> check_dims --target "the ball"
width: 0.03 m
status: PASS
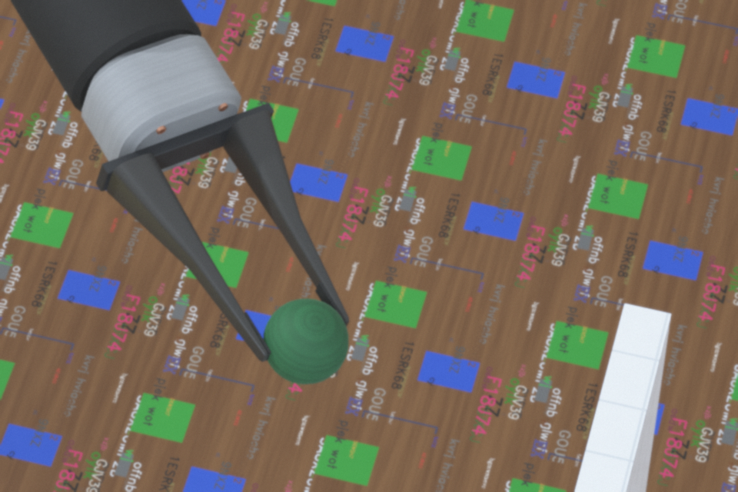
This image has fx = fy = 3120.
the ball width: 0.03 m
